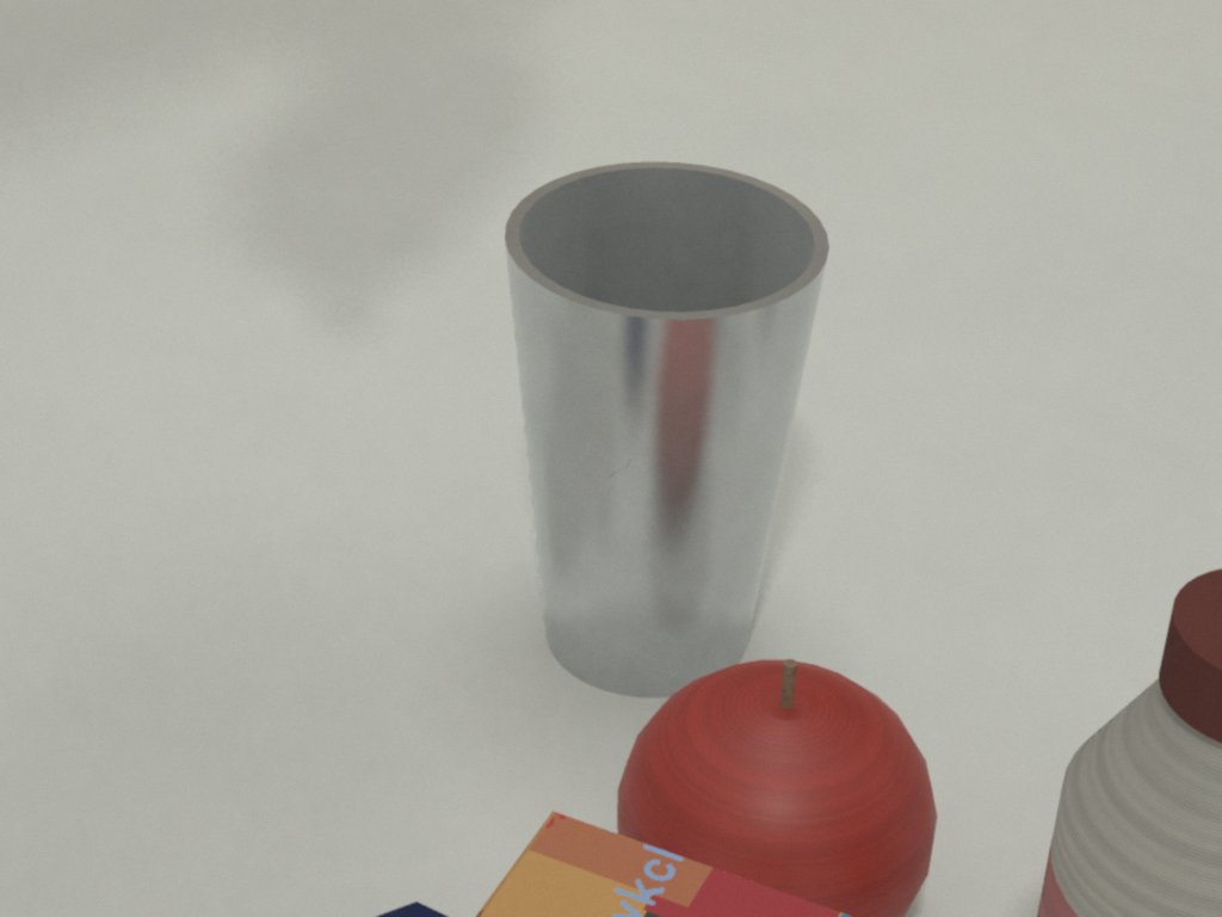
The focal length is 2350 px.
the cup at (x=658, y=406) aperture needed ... 5.8 cm
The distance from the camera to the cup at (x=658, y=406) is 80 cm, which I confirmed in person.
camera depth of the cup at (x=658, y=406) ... 80 cm
